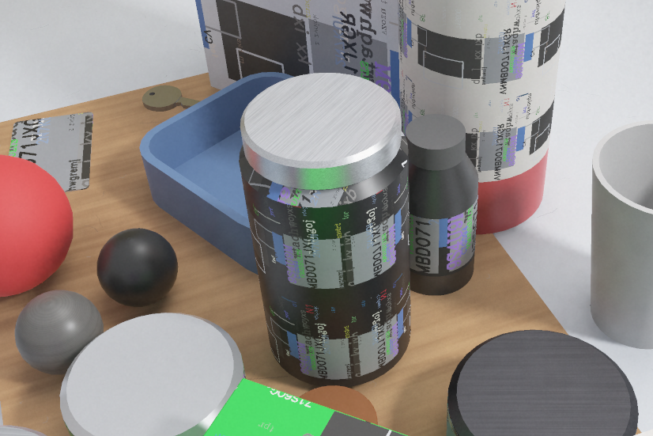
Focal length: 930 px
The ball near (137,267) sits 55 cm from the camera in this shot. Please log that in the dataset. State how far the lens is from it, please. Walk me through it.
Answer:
Depth ≈ 55.0 cm (given)
No estimate is needed, so the answer is 55.0 cm.
